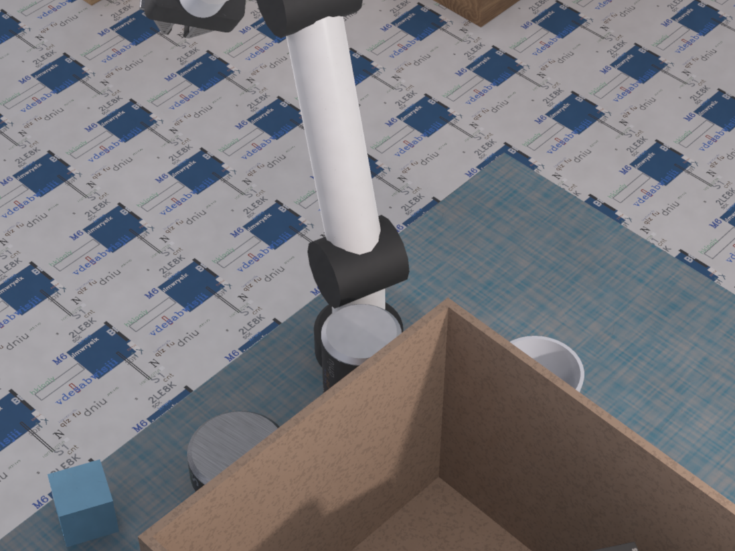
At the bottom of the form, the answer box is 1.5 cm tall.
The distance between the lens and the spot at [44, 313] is 231 cm.
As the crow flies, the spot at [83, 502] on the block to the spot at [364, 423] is 25 cm.
